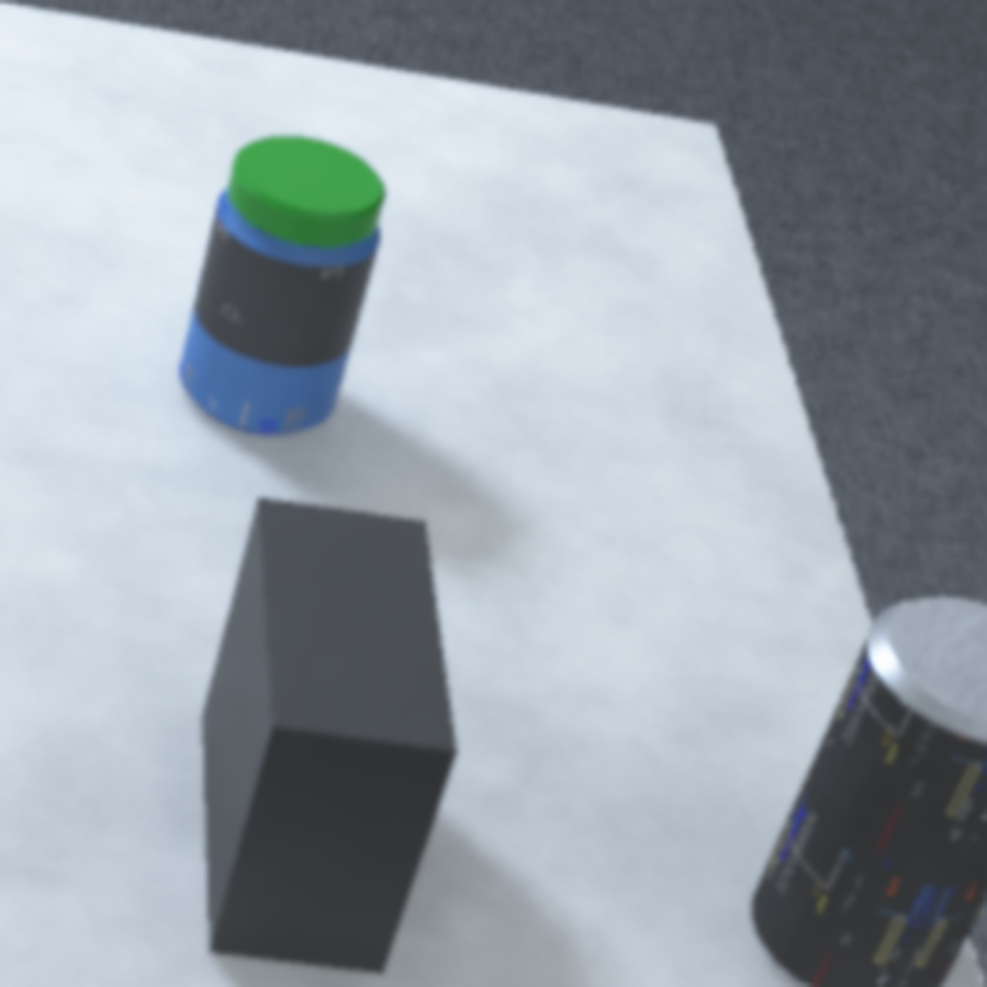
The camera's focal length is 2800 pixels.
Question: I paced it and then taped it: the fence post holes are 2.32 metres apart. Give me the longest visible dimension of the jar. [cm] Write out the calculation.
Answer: Distance from the camera ≈ 104.4 cm
Opposite edges: (242, 427), (321, 140)
Span in the image = √((321 − 242)² + (427 − 140)²) = 298 px
Actual span = distance from the camera × span in the image ÷ focal length = 104.4 × 298 ÷ 2800 = 11.1 cm
